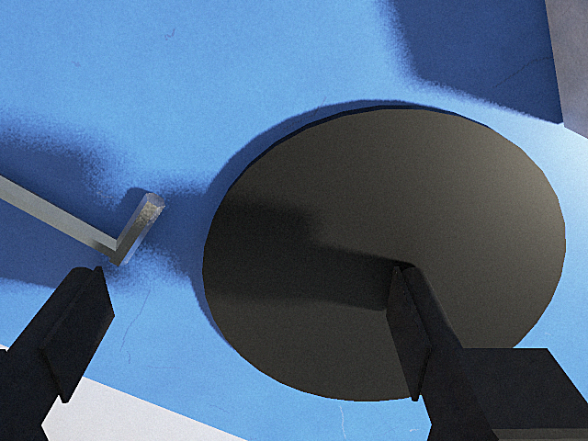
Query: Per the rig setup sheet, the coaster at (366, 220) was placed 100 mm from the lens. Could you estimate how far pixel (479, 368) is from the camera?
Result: The camera is 69 mm from pixel (479, 368).
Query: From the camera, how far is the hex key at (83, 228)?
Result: The camera is 103 mm from the hex key at (83, 228).
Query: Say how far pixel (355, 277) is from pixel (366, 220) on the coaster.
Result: I get 18 mm.
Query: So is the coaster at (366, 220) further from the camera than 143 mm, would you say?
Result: No.
